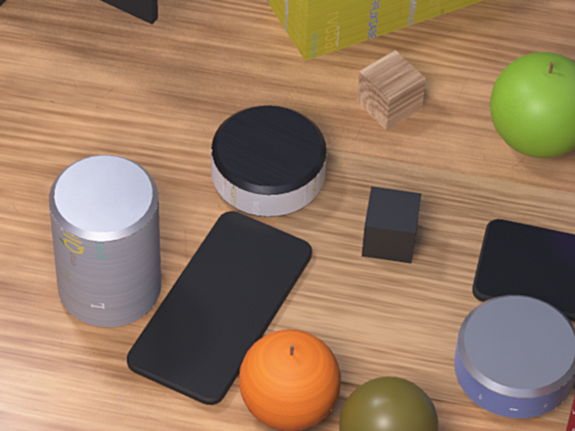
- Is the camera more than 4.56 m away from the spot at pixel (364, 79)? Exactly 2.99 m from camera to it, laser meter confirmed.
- No.
